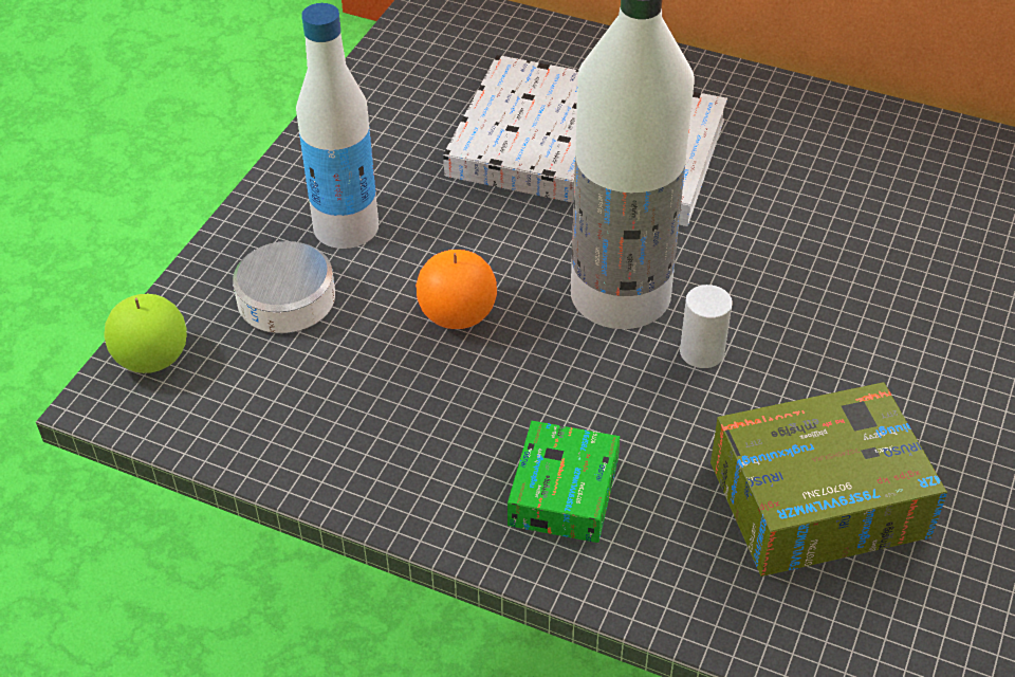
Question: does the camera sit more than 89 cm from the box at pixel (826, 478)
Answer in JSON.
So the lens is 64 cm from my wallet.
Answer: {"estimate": true}

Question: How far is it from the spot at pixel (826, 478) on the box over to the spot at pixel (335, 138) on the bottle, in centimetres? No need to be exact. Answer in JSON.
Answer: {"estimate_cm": 49}

